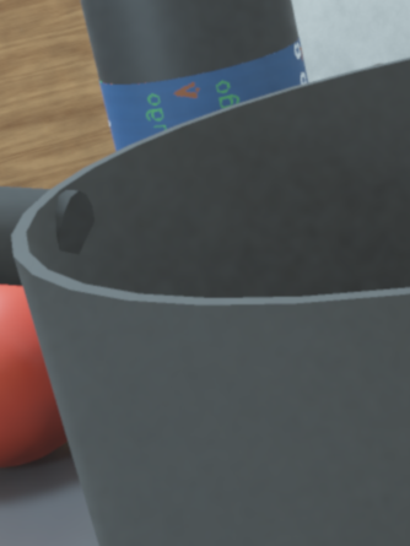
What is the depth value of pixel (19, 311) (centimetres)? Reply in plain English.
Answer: About 53.4 cm.
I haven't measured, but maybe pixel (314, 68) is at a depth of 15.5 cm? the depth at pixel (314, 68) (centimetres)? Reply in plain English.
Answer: Around 264.6 cm.
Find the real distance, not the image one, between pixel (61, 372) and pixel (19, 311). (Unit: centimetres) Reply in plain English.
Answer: I get 21.2 cm.
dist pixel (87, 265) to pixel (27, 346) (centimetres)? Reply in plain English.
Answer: approx 14.2 cm
